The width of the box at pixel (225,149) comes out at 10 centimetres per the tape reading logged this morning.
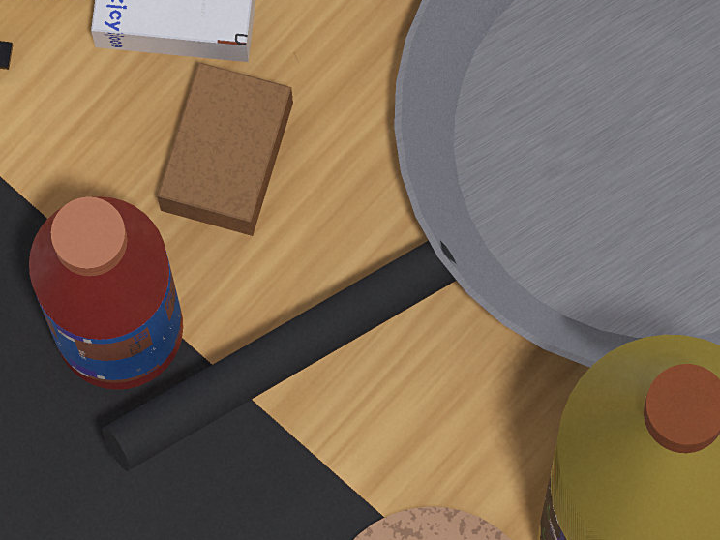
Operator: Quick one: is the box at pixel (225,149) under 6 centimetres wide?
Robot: Nope.
